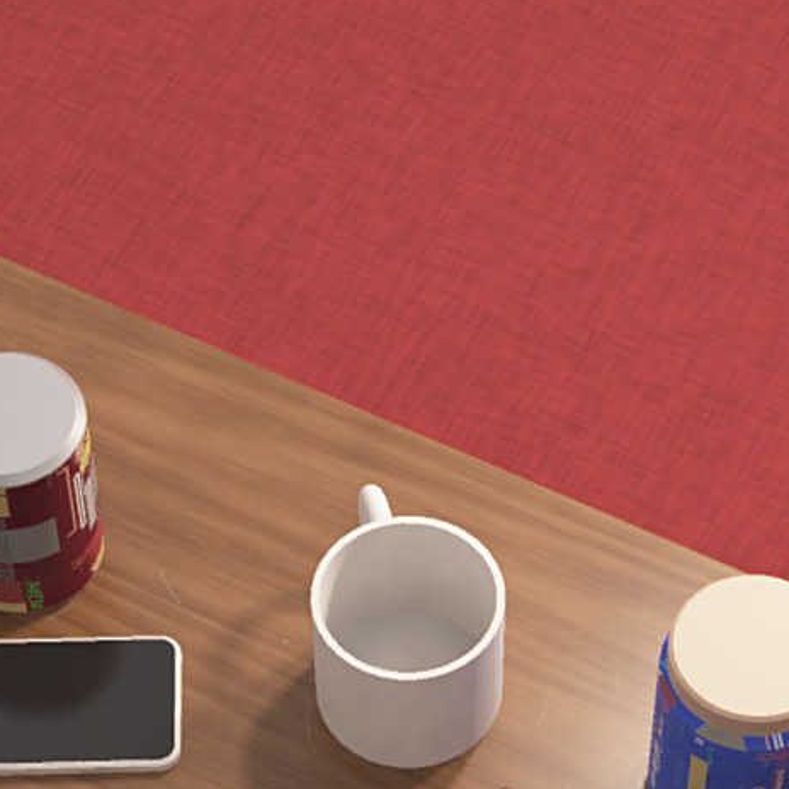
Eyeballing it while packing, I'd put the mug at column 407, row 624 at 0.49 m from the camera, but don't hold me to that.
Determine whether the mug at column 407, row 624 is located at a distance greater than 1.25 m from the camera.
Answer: yes
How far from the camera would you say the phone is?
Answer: 1.61 m
